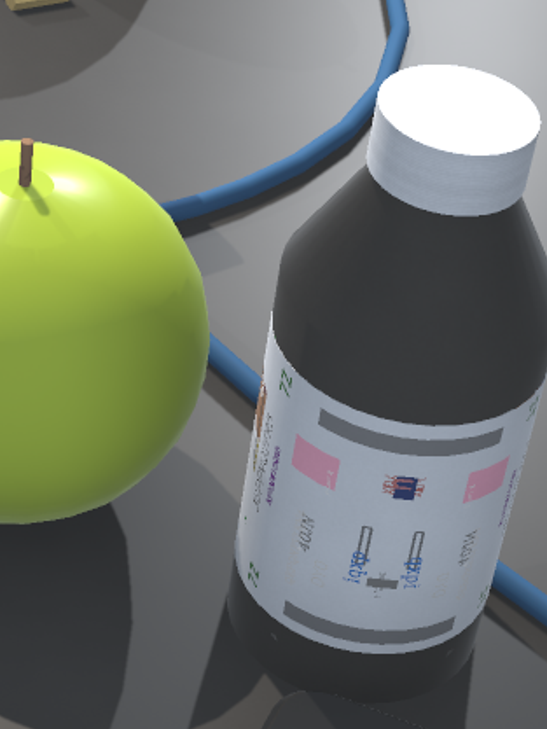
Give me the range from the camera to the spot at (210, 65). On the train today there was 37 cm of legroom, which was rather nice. Approx. 66.3 cm
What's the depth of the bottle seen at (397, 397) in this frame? Approx. 42.1 cm
